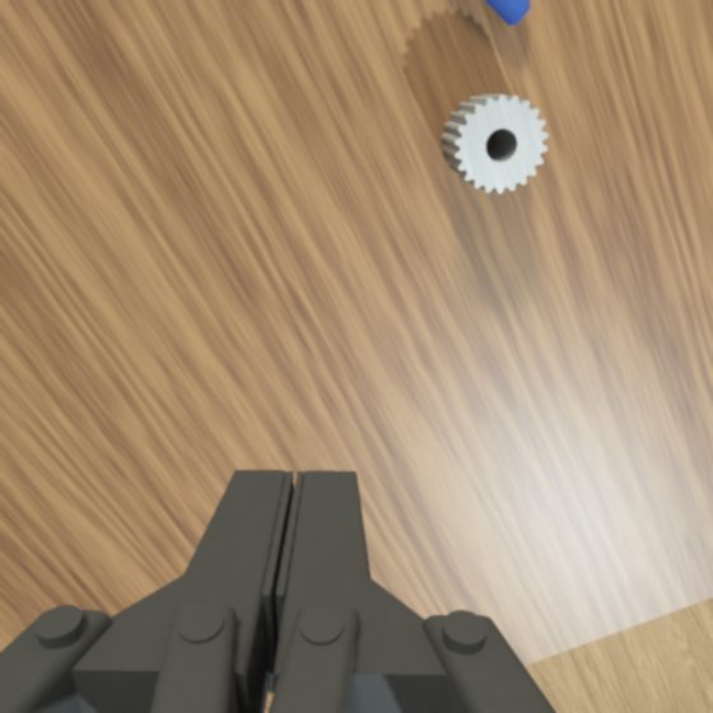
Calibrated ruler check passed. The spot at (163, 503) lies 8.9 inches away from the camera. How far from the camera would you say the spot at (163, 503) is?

8.9 inches

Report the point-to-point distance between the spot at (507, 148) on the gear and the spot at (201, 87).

3.4 inches

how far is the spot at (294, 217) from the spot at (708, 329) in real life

5.6 inches

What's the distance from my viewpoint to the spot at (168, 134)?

6.9 inches

